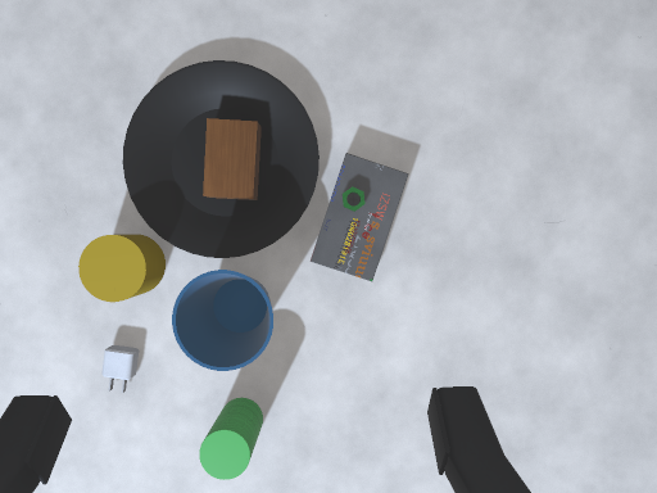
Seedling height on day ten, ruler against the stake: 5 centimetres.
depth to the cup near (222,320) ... 49.1 centimetres.
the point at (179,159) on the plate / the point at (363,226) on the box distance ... 18.8 centimetres.
